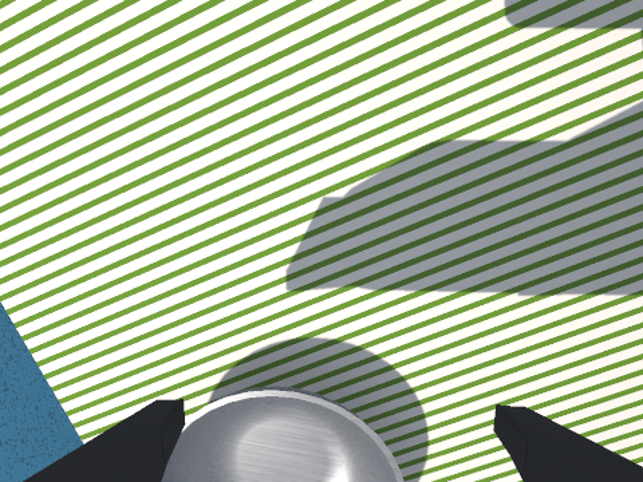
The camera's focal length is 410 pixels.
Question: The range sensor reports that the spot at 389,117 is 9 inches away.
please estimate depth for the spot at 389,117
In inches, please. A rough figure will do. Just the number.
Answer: 9

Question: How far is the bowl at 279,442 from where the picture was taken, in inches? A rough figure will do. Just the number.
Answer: 10

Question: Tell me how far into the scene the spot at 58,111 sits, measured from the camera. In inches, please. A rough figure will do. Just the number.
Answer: 9

